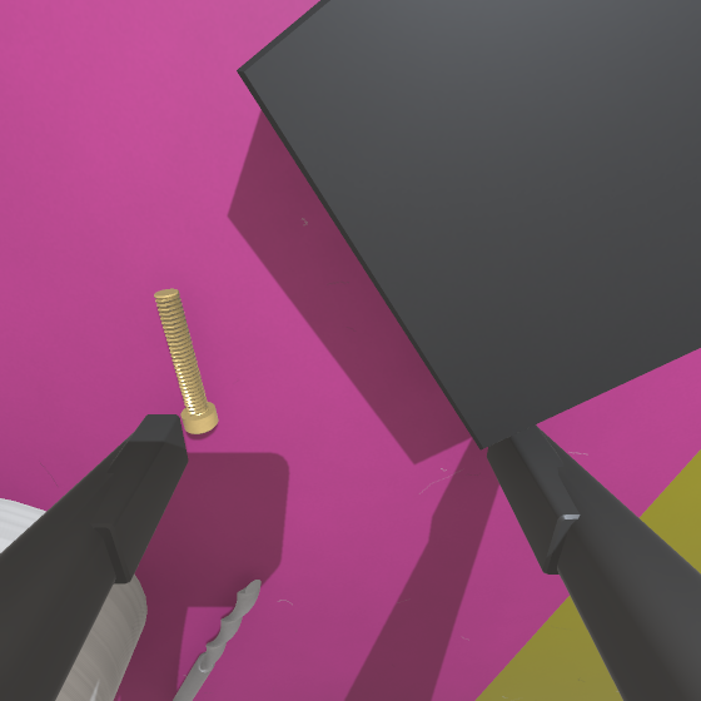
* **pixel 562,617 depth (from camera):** 15 centimetres
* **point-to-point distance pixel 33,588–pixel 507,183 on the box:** 8 centimetres
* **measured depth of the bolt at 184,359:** 9 centimetres
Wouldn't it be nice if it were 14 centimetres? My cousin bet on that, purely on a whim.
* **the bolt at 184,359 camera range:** 9 centimetres
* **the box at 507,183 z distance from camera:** 6 centimetres
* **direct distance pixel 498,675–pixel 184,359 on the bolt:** 17 centimetres
